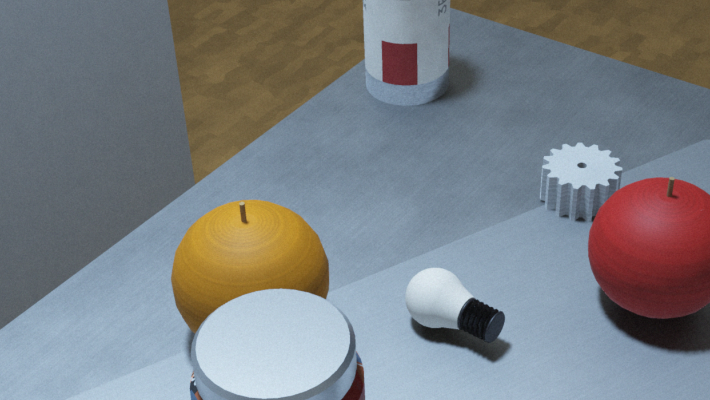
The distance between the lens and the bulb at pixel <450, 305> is 57 cm.
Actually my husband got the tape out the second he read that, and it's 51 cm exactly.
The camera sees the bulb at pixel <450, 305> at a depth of 51 cm.
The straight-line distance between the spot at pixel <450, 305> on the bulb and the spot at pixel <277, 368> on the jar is 15 cm.
